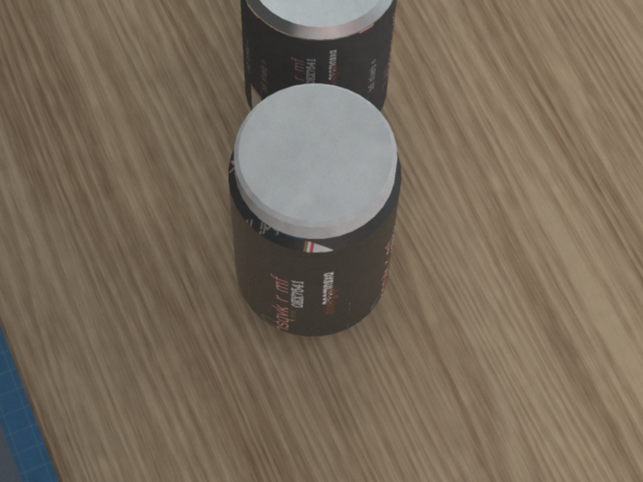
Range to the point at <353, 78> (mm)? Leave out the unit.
731

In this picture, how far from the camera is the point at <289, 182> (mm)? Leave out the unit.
641

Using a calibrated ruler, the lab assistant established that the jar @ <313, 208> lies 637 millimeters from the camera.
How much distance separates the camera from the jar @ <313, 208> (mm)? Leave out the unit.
637

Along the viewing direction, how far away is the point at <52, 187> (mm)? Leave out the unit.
777

